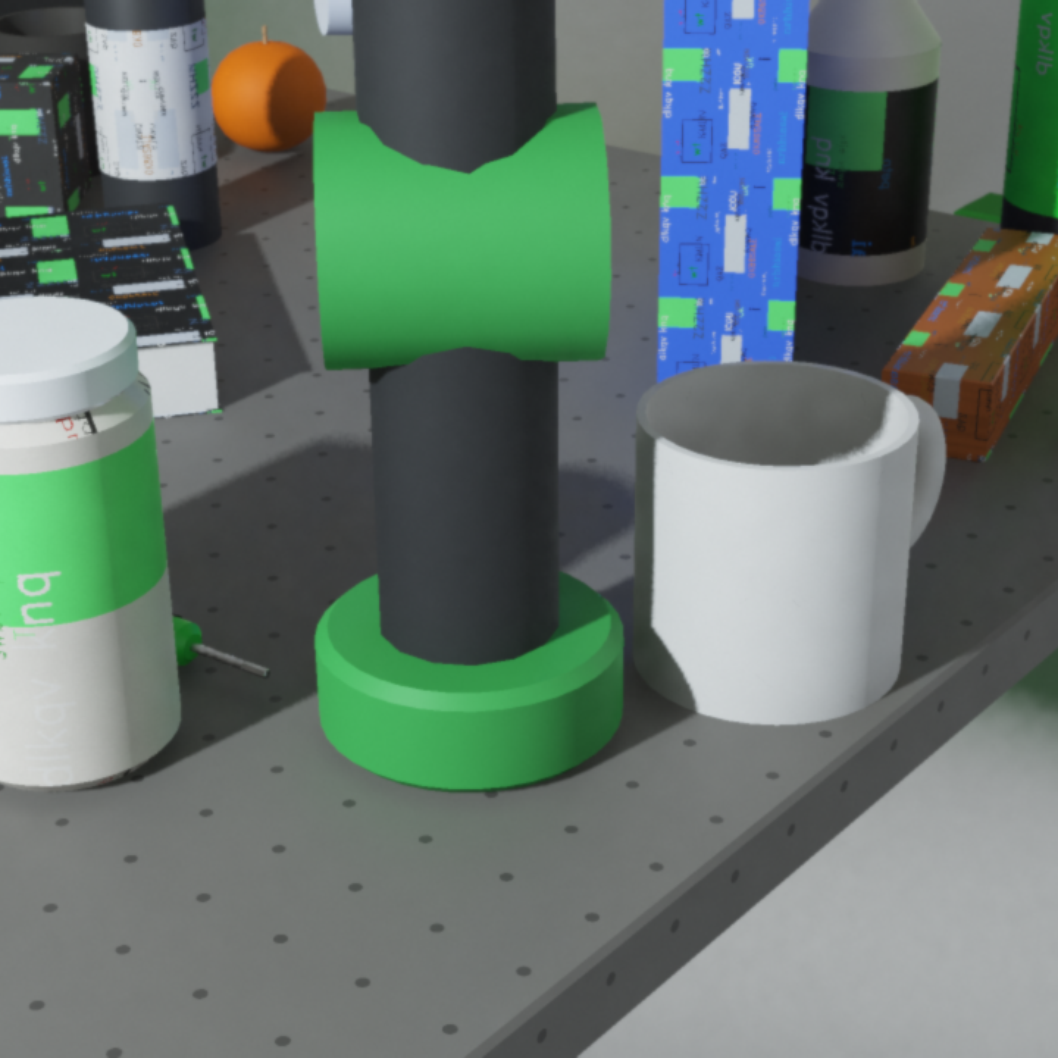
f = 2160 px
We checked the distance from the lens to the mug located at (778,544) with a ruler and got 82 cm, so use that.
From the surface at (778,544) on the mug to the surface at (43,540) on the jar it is 28 cm.
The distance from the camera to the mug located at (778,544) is 82 cm.
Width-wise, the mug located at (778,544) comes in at 11 cm.
